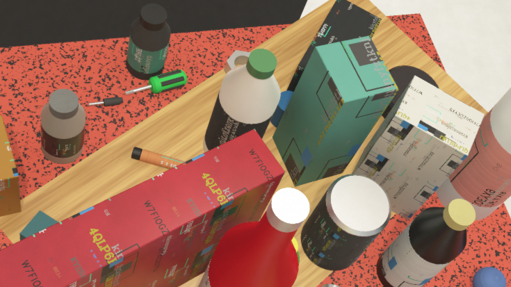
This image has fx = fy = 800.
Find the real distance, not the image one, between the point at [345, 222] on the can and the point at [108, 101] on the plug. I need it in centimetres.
32.6 centimetres.
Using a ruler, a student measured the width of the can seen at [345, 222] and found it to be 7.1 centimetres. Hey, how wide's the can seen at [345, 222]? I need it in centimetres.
7.1 centimetres.
